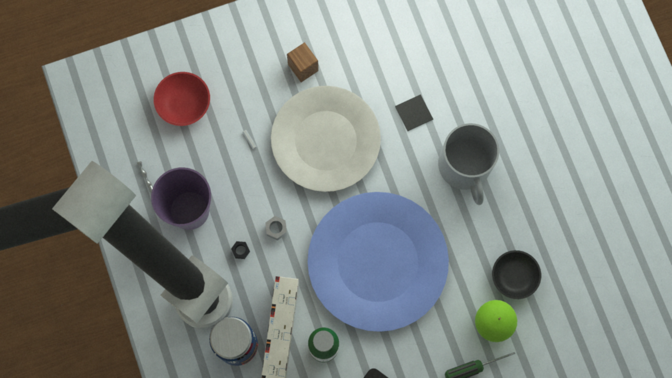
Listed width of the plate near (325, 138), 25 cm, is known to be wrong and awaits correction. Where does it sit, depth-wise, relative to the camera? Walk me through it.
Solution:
Real span: about 17.6 cm
Edge pixels: (271, 138), (380, 138)
Span in pixels = 380 - 271 = 109 px
Focal length: about 1110 px
Distance = focal length * real span / span in pixels = 1110 * 17.6 / 109 = 179.2 cm
